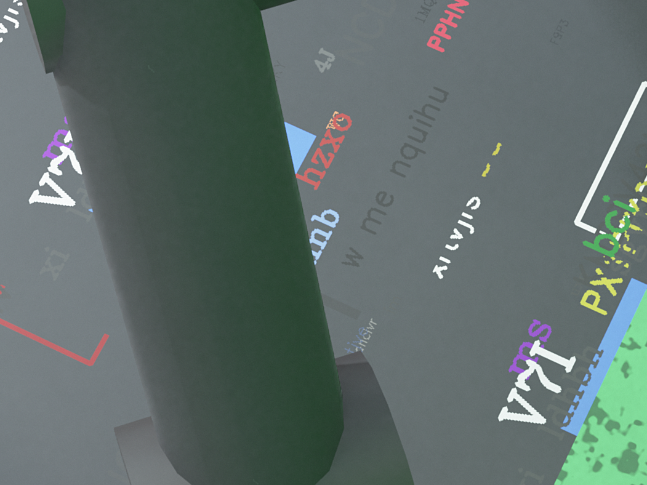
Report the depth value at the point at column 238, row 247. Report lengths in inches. 20 in.
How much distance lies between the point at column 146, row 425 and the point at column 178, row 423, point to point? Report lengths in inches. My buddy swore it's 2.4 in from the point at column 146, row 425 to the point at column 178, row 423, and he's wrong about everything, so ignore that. 1.3 in.
